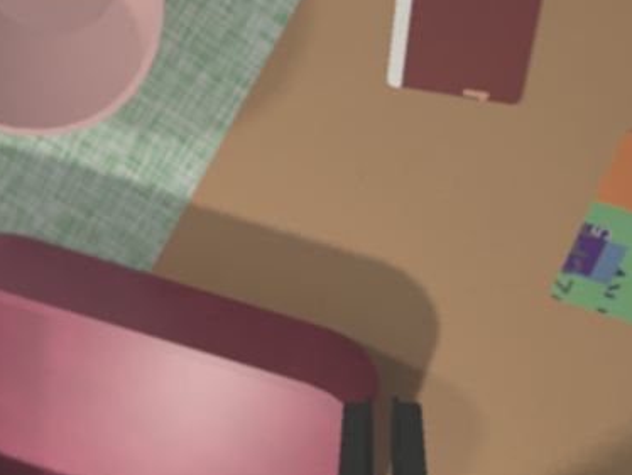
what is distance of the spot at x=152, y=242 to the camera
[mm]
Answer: 420
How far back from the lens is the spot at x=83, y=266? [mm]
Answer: 423
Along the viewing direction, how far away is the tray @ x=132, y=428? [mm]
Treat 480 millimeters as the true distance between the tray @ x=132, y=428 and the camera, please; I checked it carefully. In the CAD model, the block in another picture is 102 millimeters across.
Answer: 480
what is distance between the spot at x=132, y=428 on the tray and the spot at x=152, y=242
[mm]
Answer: 123
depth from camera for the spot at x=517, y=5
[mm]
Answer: 319
